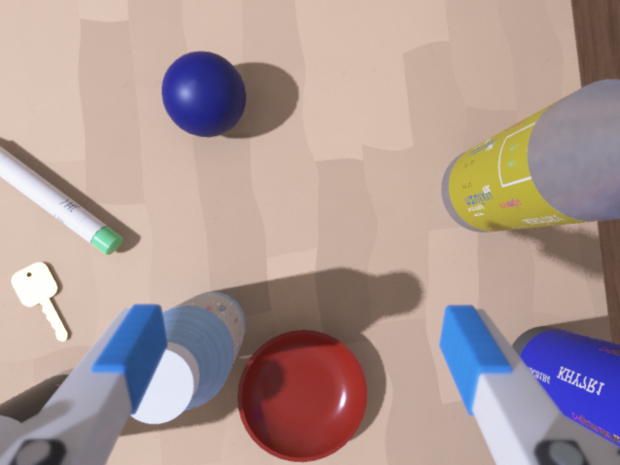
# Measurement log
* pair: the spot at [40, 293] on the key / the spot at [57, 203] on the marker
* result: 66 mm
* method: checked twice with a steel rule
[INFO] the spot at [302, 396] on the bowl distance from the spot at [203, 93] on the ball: 220 mm
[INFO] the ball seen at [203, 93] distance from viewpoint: 265 mm
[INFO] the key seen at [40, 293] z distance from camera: 301 mm
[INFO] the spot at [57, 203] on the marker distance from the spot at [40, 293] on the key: 66 mm
